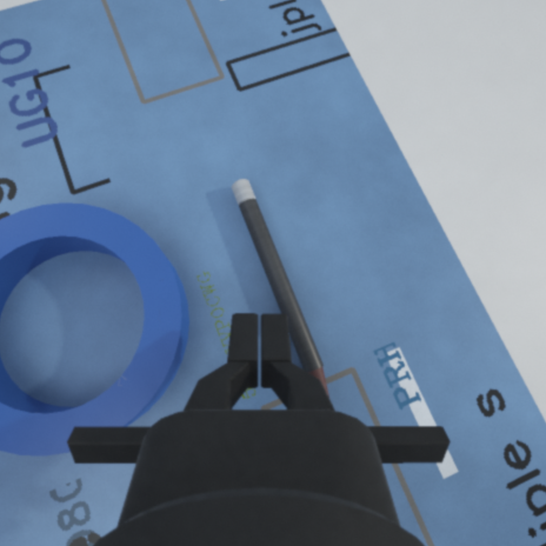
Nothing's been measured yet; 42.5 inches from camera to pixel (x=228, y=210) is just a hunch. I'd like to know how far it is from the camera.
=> 8.1 inches.
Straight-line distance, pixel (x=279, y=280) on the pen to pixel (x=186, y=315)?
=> 1.9 inches.
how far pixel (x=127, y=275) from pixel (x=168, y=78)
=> 4.6 inches.
